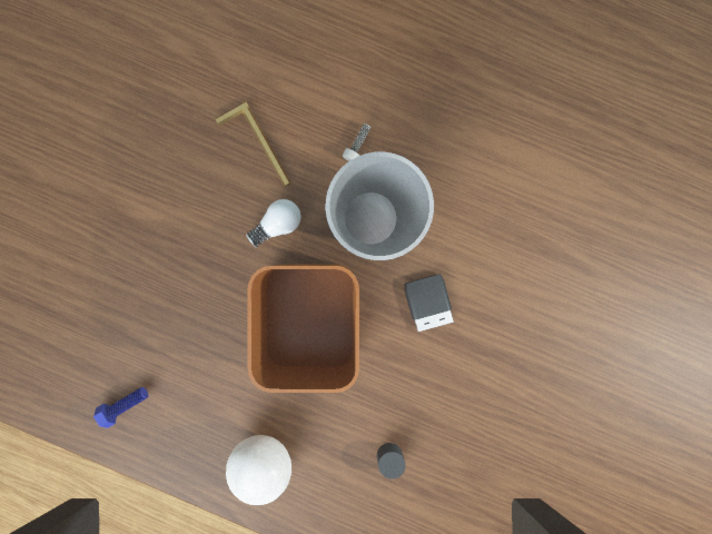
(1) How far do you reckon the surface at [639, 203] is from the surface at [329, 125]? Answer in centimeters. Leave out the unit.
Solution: 29.2
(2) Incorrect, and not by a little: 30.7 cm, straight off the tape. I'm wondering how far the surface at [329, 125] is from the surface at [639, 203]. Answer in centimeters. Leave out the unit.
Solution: 30.7
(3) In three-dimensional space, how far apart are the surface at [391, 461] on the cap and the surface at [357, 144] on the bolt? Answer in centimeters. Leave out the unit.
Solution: 29.8
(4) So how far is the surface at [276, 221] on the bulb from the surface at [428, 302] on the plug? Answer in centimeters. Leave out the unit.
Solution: 16.2
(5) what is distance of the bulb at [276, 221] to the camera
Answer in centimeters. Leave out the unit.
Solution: 44.8
